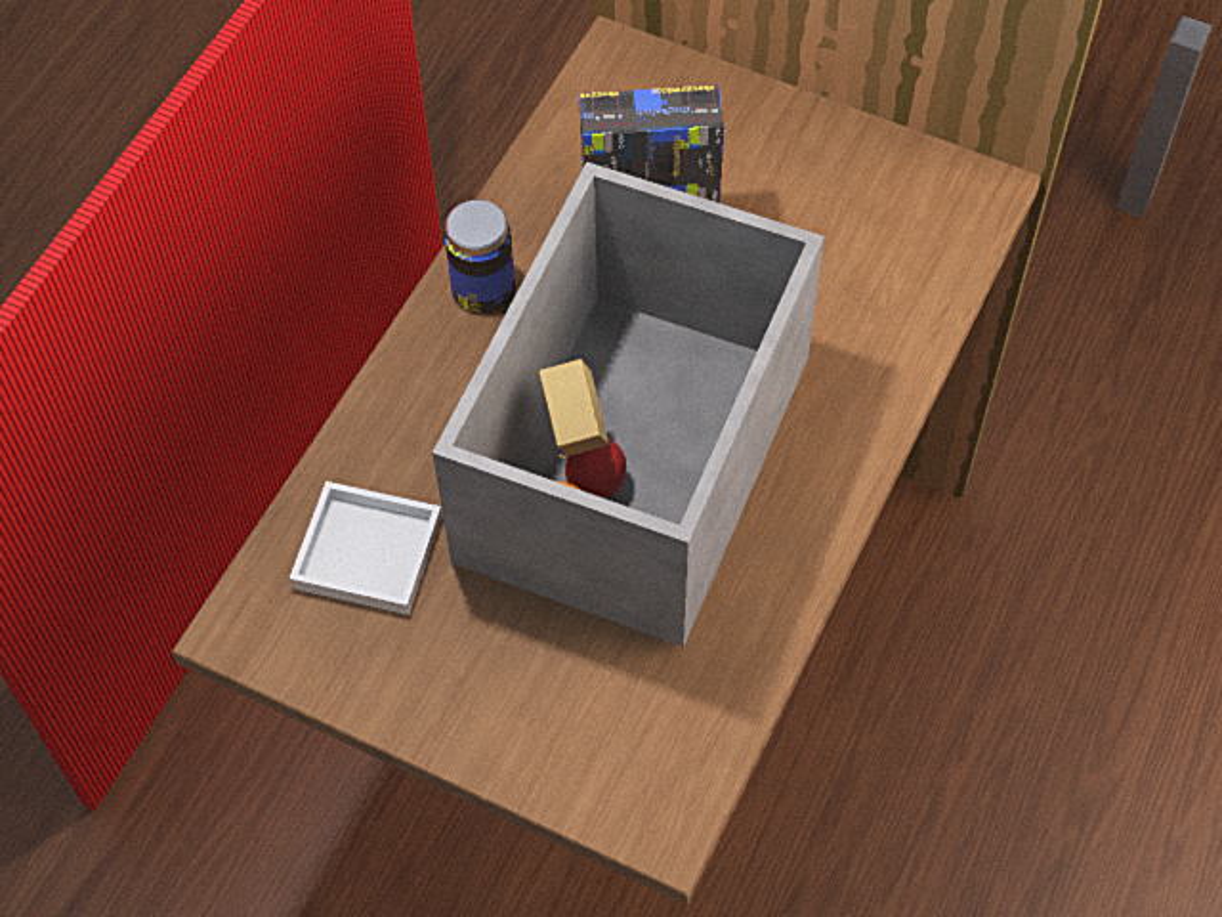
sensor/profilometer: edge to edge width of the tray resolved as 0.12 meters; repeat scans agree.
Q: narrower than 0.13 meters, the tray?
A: yes
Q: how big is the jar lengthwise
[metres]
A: approximately 0.12 meters
